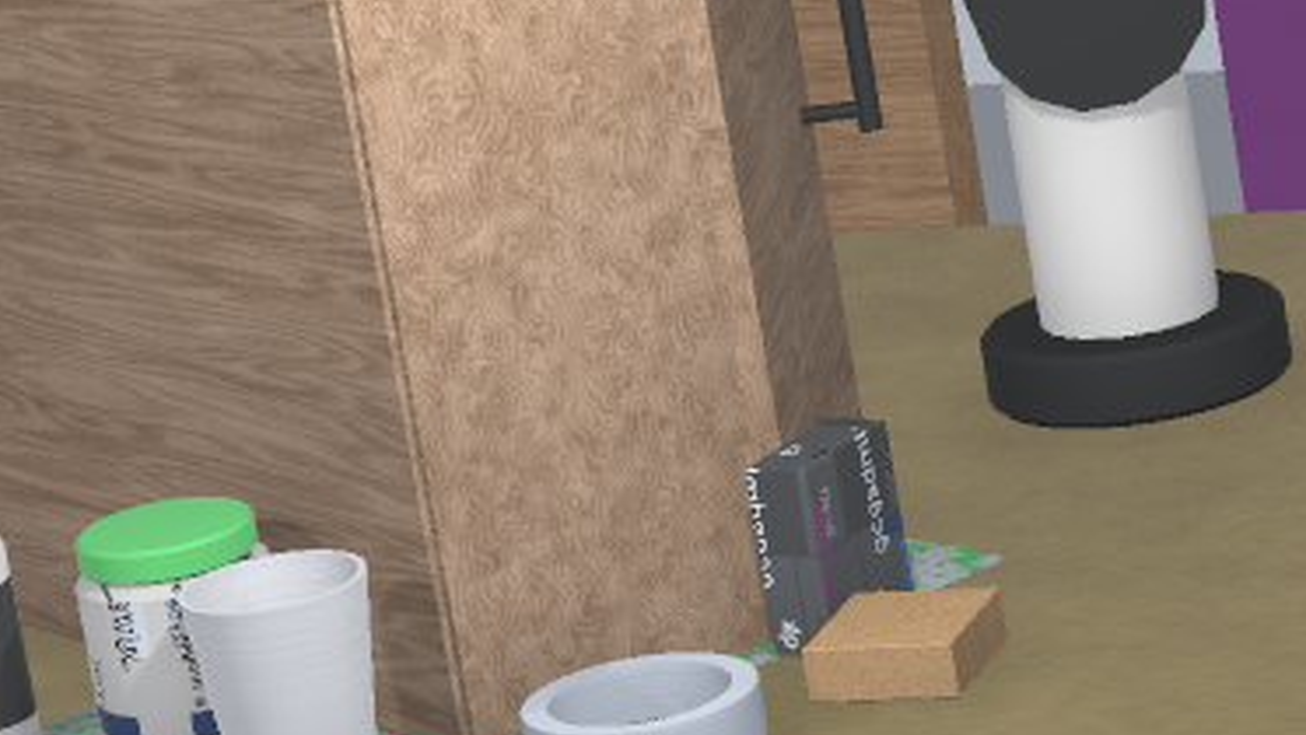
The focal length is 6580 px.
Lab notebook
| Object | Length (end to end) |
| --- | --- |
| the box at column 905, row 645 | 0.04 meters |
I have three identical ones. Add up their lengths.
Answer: 0.12 meters
